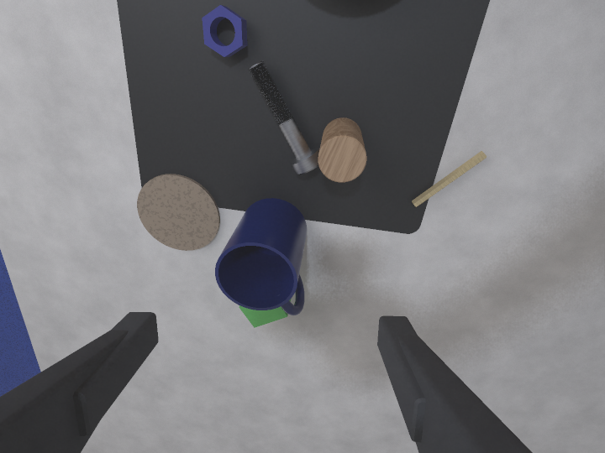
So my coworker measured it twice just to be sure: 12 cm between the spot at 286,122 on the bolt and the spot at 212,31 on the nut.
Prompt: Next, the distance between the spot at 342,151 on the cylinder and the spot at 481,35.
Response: Roughly 19 cm

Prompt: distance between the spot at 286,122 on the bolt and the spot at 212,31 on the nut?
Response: 12 cm

